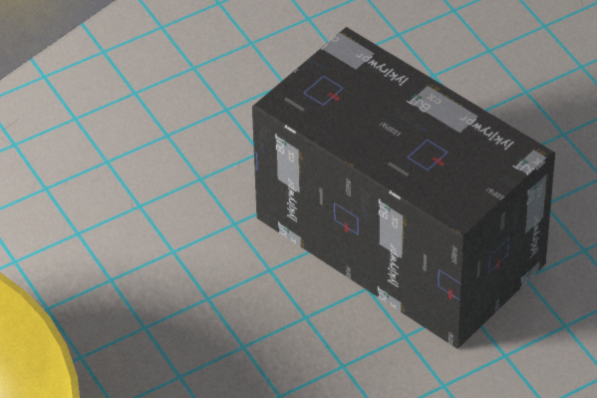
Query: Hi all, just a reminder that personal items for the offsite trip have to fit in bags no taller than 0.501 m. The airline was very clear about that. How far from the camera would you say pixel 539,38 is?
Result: about 1.326 m
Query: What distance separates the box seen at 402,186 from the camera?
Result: about 1.161 m
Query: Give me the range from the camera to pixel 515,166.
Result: about 1.167 m
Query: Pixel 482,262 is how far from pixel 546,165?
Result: about 0.051 m
